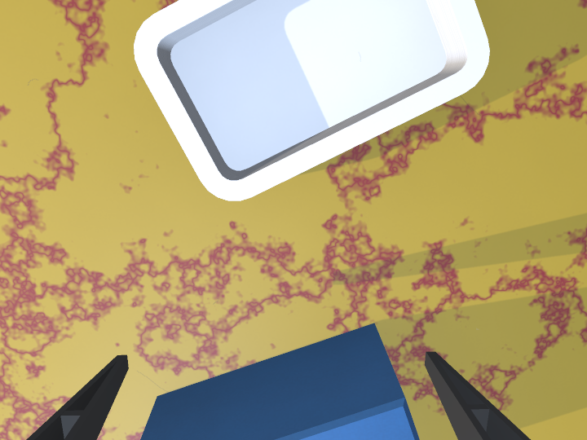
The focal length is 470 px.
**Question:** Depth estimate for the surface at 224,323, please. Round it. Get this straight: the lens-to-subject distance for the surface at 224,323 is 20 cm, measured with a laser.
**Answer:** 20 cm

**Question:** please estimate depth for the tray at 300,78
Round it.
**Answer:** approx. 17 cm

